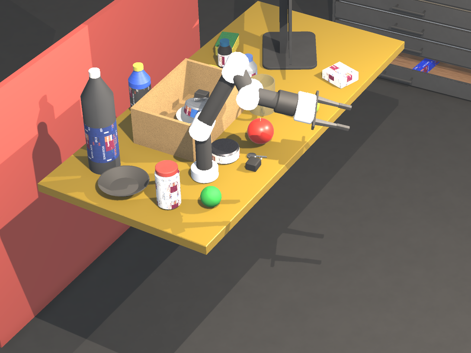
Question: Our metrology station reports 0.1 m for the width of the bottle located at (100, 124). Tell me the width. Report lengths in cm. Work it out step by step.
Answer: Physical span: about 10.0 cm, as given
So the width is 10.0 cm.
